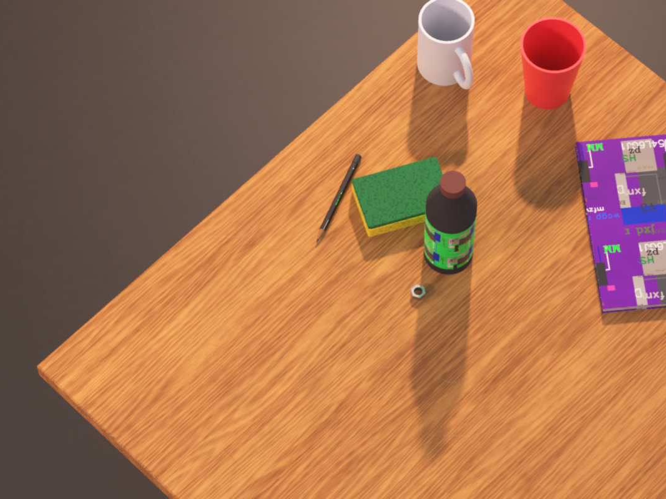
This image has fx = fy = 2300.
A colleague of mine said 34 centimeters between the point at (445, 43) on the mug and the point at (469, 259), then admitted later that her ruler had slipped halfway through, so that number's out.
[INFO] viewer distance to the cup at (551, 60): 292 centimeters.
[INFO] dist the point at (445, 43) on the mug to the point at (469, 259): 27 centimeters.
